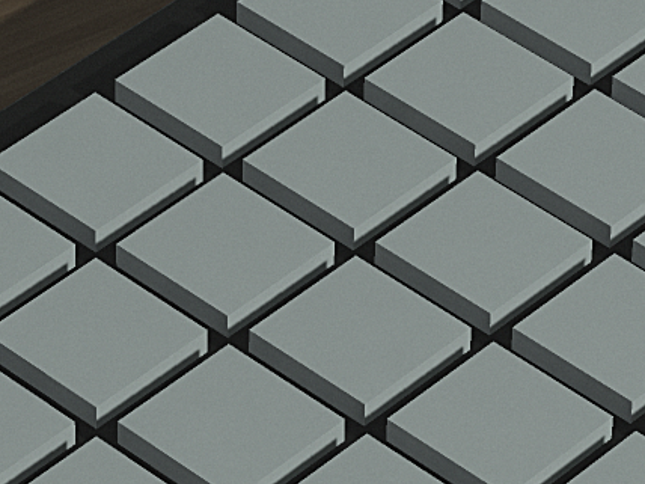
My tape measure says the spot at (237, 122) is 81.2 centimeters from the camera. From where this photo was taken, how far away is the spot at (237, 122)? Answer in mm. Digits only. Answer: 812
